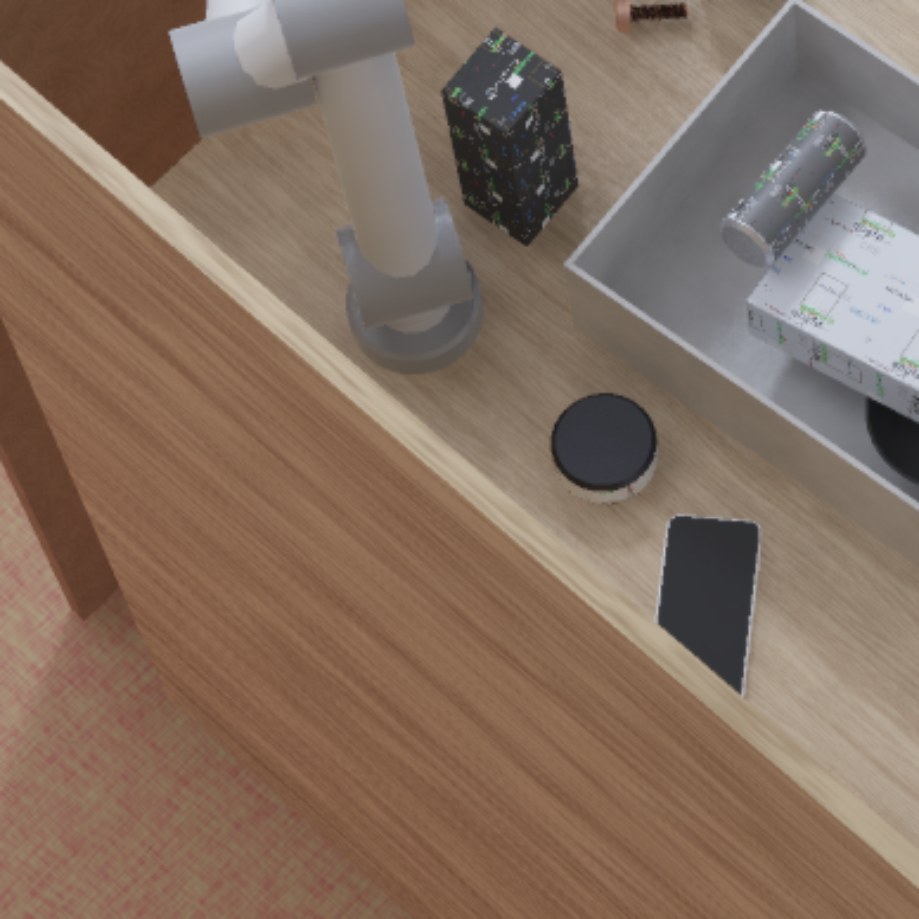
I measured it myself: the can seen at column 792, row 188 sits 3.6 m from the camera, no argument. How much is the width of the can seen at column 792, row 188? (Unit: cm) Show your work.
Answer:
Depth = 360.0 cm (as stated)
Edges: (767, 167), (818, 210)
Size in pixels = √((818 − 767)² + (210 − 167)²) = 67 px
Focal length ≈ 4540 px
Physical size = depth × size in pixels / focal length = 360.0 × 67 / 4540 = 5.3 cm
